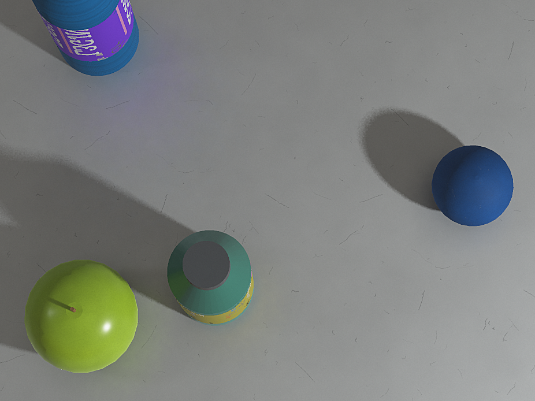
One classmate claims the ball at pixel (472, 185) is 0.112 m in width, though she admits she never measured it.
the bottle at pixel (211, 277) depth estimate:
0.939 m
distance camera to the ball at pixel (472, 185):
1.014 m
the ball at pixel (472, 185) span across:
0.056 m
